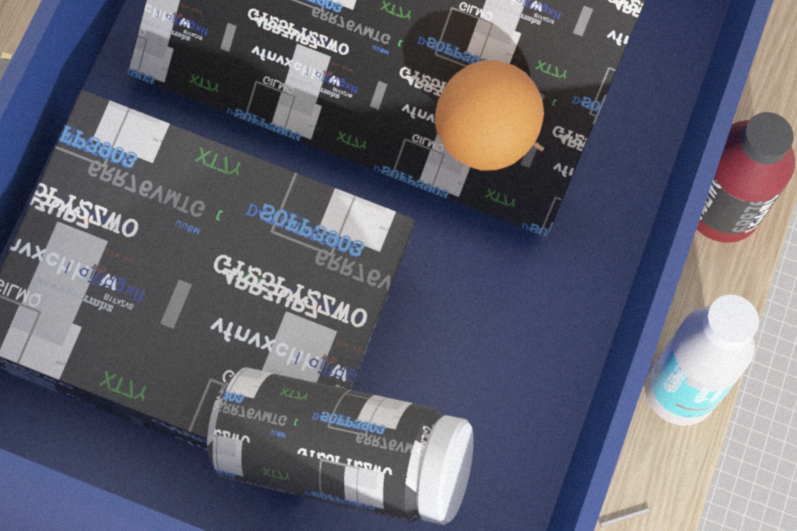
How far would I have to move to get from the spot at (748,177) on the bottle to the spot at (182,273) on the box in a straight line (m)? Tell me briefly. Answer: Estimated: 0.36 metres.
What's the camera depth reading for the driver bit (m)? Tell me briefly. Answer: Maybe 1.36 metres.
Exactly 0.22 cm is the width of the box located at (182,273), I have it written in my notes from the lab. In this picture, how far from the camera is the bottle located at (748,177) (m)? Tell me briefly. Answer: 1.38 metres or so.
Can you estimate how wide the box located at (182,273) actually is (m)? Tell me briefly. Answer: About 0.22 metres, going by the photo. Is 0.22 cm a typo?
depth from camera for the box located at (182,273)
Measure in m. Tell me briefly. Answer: I'd say 1.32 metres.
